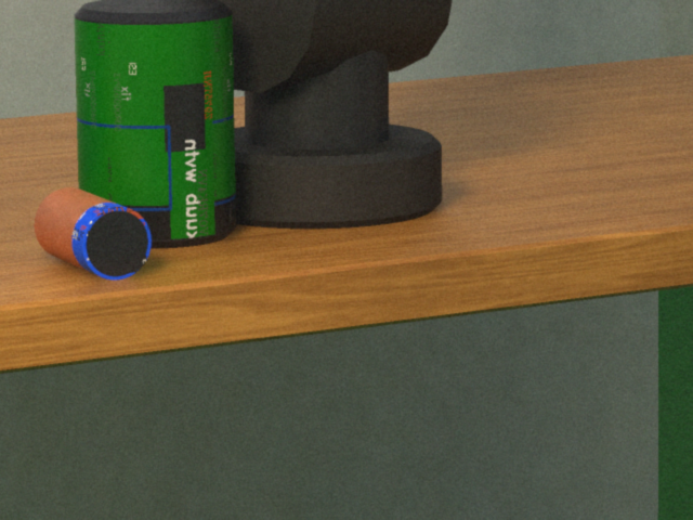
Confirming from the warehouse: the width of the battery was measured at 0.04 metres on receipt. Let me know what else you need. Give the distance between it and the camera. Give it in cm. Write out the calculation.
Actual span = 4.0 cm (from the question)
Edge pixels: (79, 267), (106, 199)
Span in pixels = √((106 - 79)² + (267 - 199)²) = 73 px
Focal length ≈ 3850 px
Depth = focal length · actual span / span in pixels = 3850 · 4.0 / 73 = 211.0 cm
